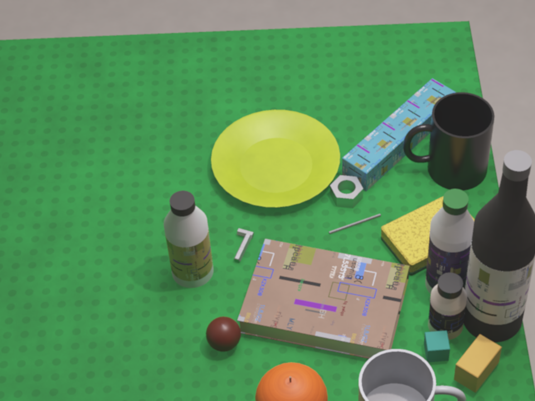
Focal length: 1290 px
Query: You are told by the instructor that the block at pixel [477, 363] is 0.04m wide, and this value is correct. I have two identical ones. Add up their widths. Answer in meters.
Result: 0.08m
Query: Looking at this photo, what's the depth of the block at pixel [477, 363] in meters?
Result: 1.61m
